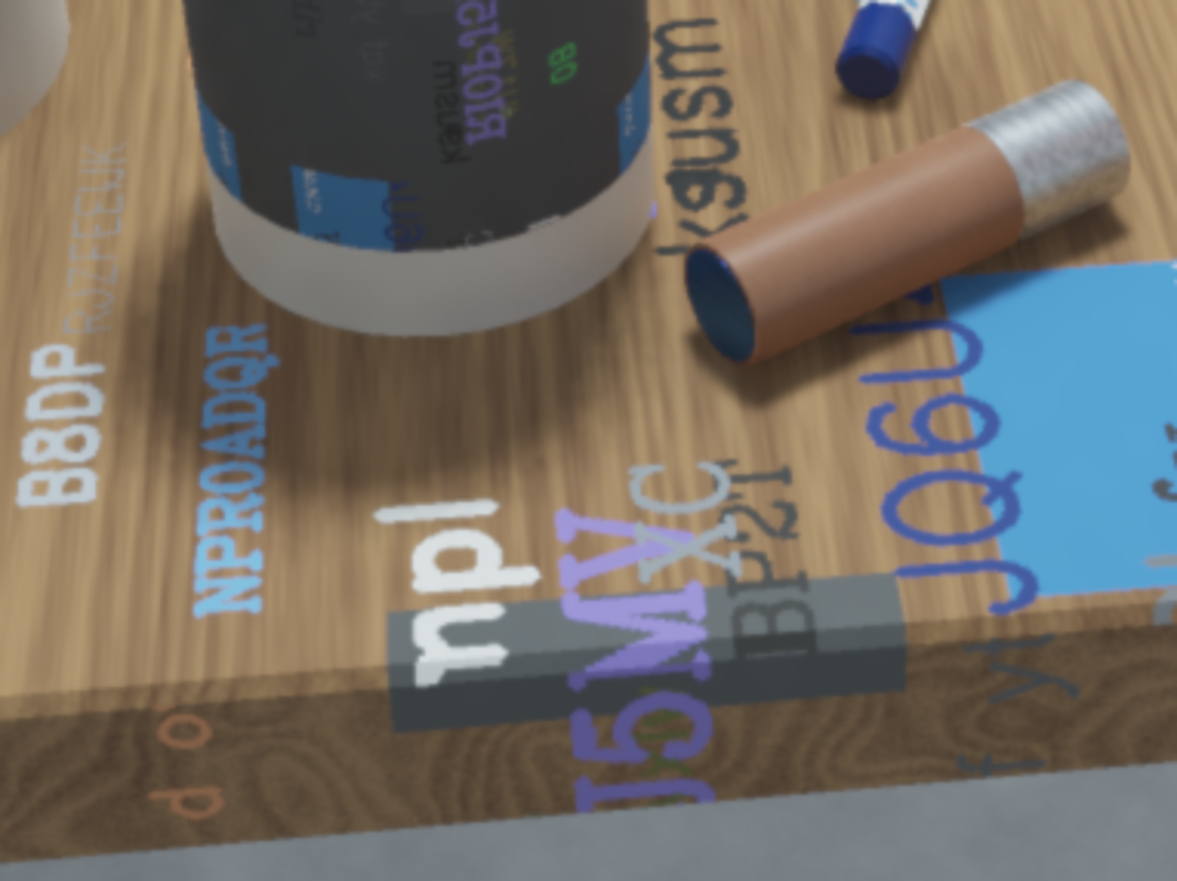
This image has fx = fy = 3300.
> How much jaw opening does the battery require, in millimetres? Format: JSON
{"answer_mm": 17}
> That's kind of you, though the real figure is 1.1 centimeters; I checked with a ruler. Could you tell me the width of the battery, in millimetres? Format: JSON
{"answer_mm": 11}
